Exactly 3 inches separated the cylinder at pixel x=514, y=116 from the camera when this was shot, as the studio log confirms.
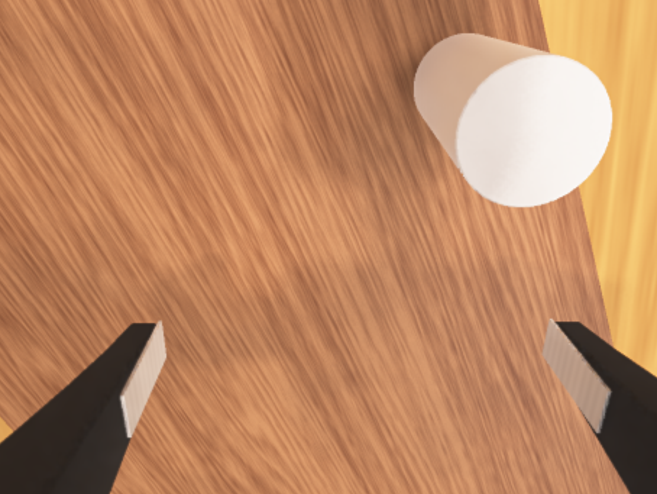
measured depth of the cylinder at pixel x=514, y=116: 3 inches.
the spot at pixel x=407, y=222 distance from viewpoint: 5 inches.
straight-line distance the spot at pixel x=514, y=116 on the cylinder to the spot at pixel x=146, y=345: 3 inches.
